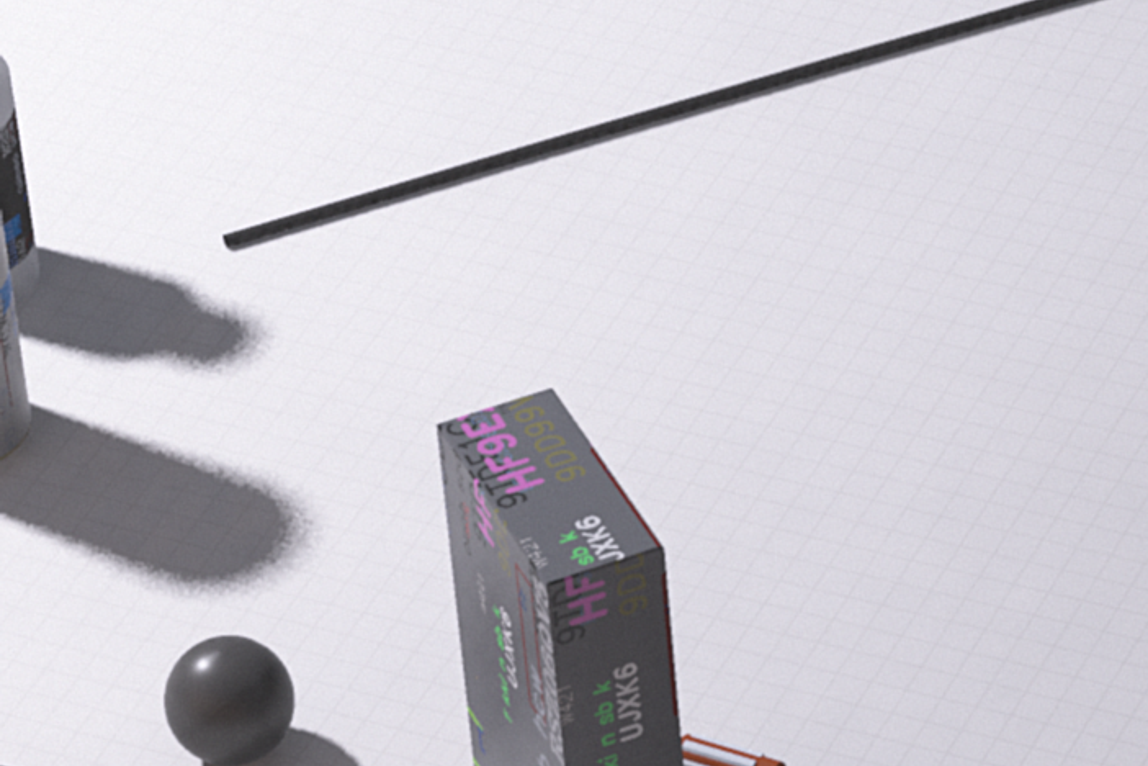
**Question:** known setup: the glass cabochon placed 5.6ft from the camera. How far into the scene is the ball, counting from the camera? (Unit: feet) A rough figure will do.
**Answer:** ~9ft

